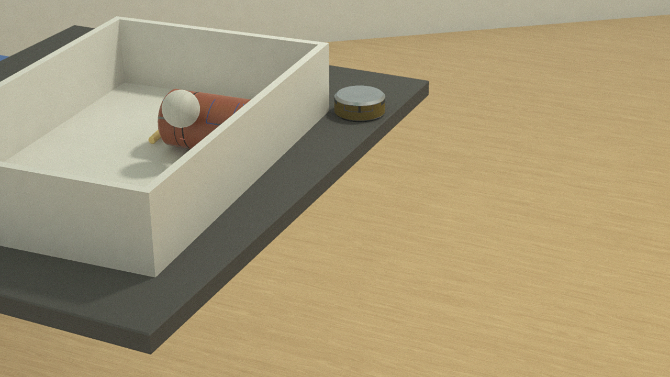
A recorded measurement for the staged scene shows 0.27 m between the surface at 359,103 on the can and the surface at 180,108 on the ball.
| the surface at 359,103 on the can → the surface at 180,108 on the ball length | 0.27 m |
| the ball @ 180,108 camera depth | 1.47 m |
